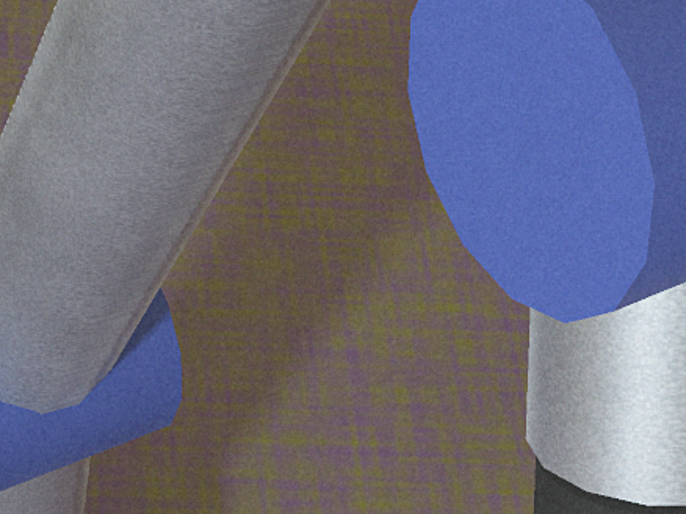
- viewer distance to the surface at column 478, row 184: 41.6 centimeters
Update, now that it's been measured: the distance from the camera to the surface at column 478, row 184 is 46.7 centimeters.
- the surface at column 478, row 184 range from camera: 46.7 centimeters
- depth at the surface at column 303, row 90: 108.1 centimeters
